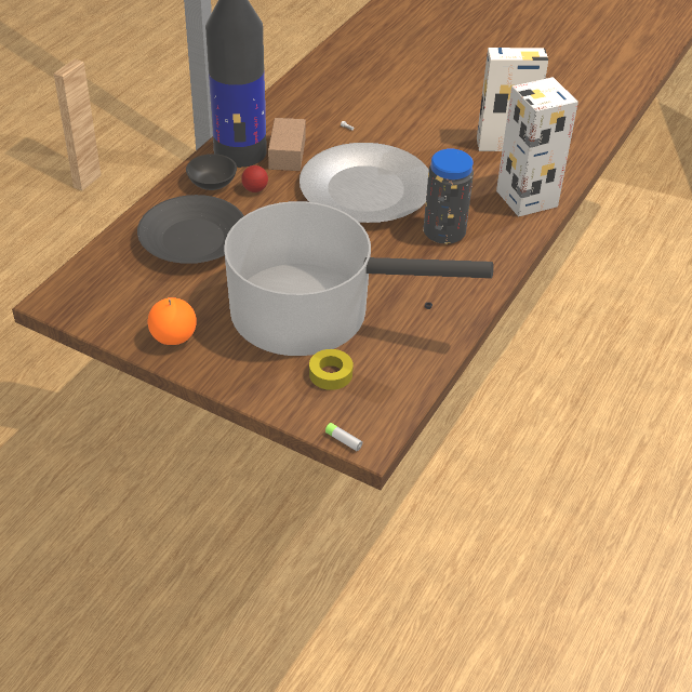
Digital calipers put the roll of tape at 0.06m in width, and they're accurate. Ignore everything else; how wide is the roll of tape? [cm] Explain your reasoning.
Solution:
Actual size: about 6.0 cm (given)
No estimate is needed, so the answer is 6.0 cm.
